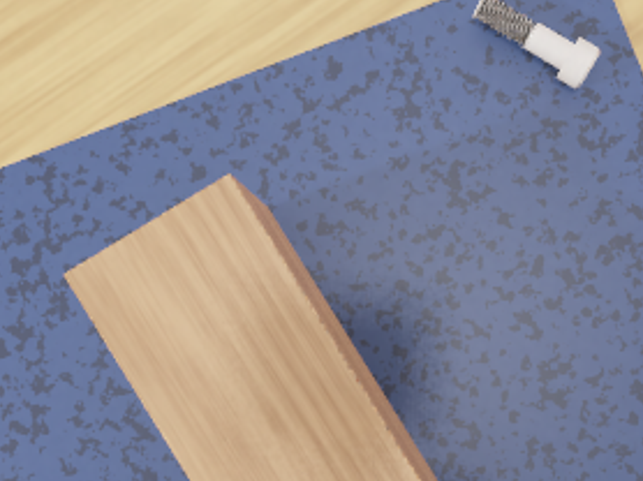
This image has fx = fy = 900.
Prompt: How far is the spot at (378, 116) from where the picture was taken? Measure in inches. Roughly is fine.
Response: approx. 10 in

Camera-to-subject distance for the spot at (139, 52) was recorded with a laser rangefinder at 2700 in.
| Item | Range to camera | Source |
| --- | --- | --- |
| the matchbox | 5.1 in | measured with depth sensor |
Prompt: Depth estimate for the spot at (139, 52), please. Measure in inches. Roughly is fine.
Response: Roughly 11 in. The 2700 in figure must have the wrong number or unit.

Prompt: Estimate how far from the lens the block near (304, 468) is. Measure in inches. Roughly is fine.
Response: approx. 8 in

